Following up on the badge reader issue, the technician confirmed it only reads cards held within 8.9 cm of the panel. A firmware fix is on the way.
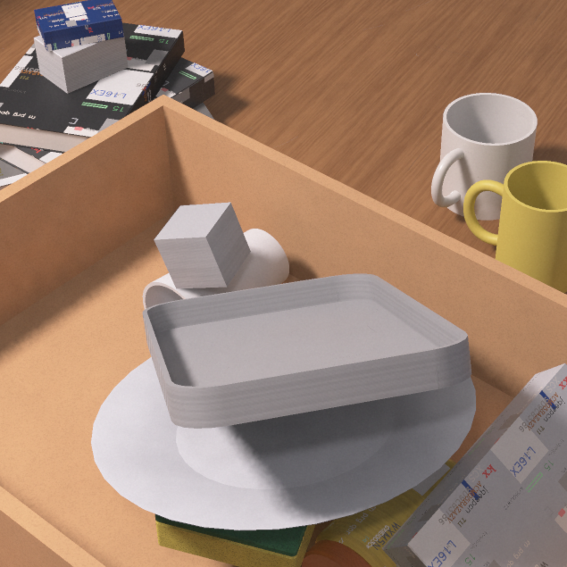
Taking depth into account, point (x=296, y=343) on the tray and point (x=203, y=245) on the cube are 14.6 cm apart.
